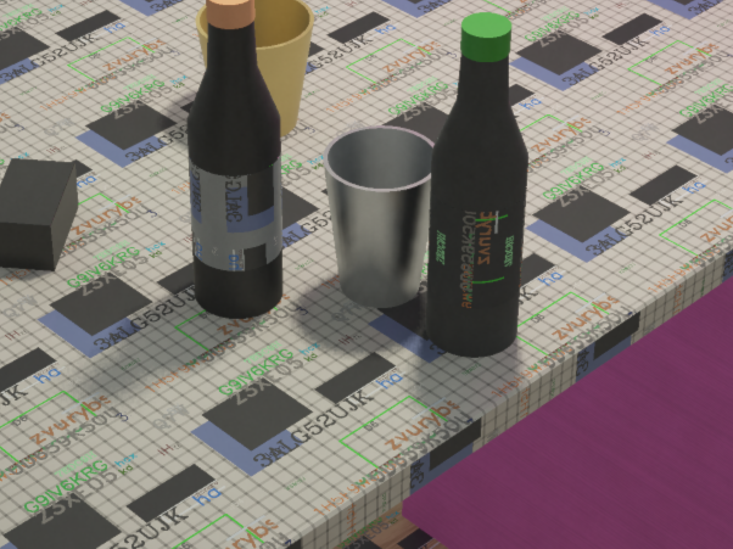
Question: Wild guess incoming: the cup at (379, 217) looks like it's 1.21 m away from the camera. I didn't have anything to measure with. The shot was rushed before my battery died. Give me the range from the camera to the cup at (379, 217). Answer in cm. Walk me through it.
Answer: Real size: about 12.0 cm
Endpoints: (368, 305), (380, 126)
Apparent size = sqrt((380 - 368)^2 + (305 - 126)^2) = 179 px
Focal length: about 2130 px
Distance = focal length * real size / apparent size = 2130 * 12.0 / 179 = 142.8 cm
